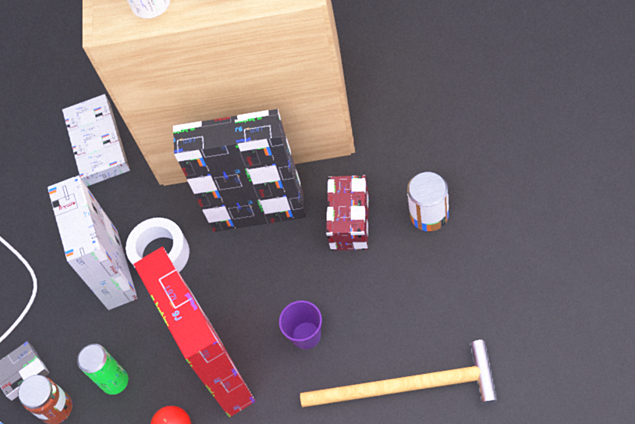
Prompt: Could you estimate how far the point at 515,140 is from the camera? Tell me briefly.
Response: About 1.98 metres from the camera.

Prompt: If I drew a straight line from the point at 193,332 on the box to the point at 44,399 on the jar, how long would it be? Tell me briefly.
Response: ~0.38 metres

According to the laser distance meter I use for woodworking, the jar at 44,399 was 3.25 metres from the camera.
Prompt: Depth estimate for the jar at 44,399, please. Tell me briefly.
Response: Using the given value, 3.25 metres.

